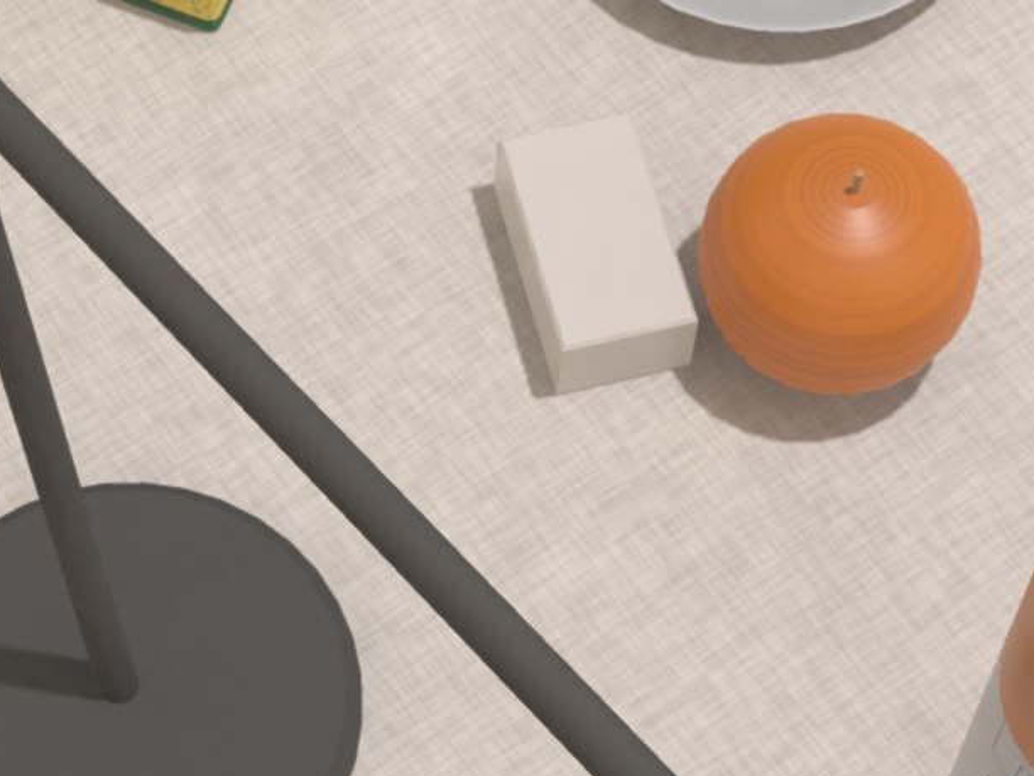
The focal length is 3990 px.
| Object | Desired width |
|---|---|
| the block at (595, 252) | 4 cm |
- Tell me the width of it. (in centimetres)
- approximately 5 cm
